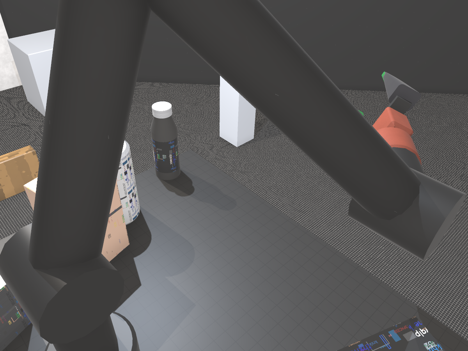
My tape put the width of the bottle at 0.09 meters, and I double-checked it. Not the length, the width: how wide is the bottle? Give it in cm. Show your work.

Real span = 9.0 cm (from the question)
There's nothing to calculate: the width is 9.0 cm.
